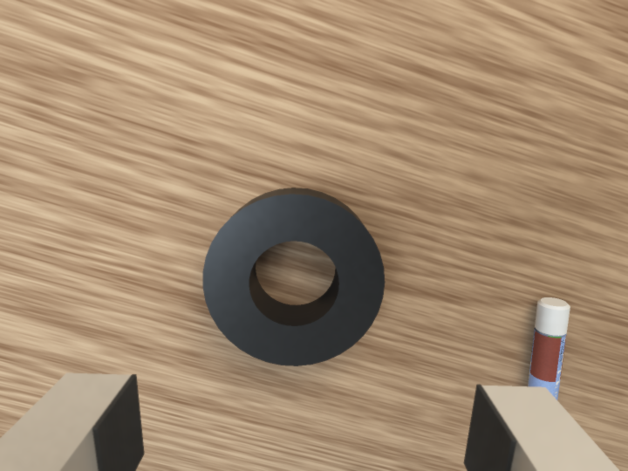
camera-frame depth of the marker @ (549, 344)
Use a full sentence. Measured from the camera, the marker @ (549, 344) is 16 cm away.
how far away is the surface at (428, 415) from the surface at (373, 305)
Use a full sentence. The Euclidean distance from the surface at (373, 305) to the surface at (428, 415) measures 7 cm.
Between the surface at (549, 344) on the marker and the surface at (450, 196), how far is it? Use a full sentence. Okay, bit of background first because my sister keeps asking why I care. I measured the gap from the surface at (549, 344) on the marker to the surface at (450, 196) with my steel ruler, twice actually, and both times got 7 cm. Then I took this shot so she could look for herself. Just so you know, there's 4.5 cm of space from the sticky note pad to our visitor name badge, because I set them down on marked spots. As the crow flies, the surface at (549, 344) on the marker to the surface at (450, 196) is 7 cm.
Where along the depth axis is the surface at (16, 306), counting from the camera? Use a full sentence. The scene depth at the surface at (16, 306) is 16 cm.
